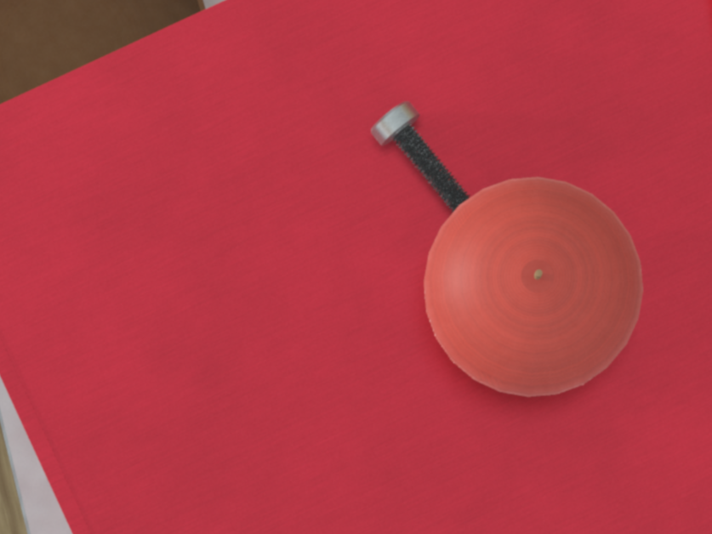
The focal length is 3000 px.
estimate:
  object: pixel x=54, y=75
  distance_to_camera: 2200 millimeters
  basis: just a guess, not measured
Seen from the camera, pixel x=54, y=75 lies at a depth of 1726 millimeters.
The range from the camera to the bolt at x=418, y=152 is 1142 millimeters.
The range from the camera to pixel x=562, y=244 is 1076 millimeters.
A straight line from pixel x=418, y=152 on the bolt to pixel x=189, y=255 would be 96 millimeters long.
